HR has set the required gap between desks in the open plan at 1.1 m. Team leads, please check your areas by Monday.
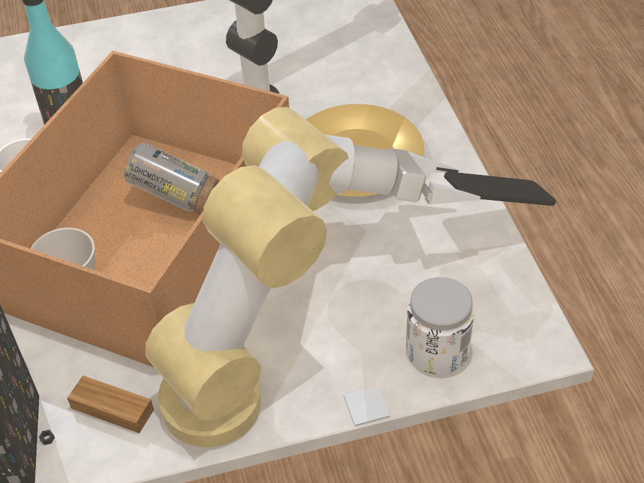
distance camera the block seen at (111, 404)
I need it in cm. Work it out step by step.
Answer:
True size ~ 10.7 cm
Opposite edges: (73, 390), (148, 417)
Size in pixels = sqrt((148 - 73)**2 + (417 - 390)**2) = 80 px
Focal length ~ 1020 px
Distance = focal length * true size / size in pixels = 1020 * 10.7 / 80 = 136.4 cm
